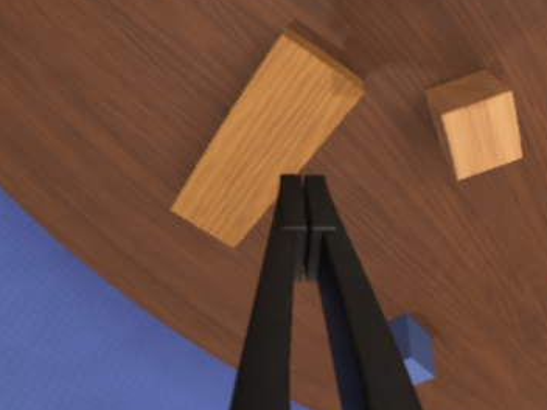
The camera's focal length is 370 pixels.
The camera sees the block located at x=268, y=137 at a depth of 21.9cm.
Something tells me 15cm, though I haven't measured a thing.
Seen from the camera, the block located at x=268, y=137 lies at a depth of 21.9cm.
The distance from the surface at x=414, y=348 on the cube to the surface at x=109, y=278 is 32.1cm.
